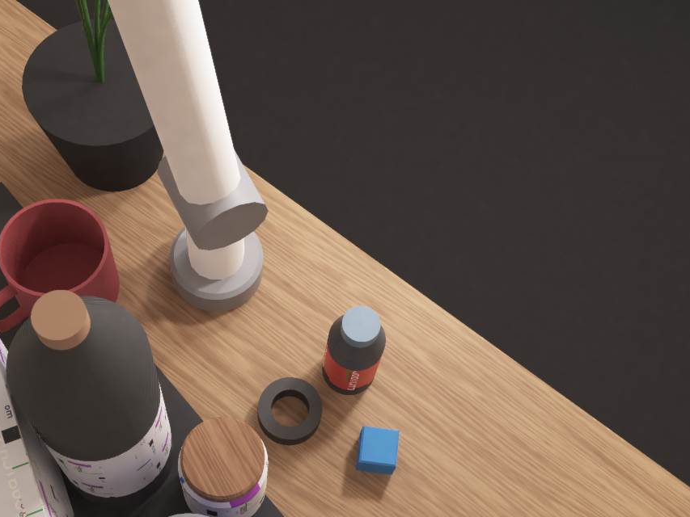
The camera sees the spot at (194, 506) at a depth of 0.8 m.
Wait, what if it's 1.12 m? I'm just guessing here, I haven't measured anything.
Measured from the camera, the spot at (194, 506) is 0.8 m away.
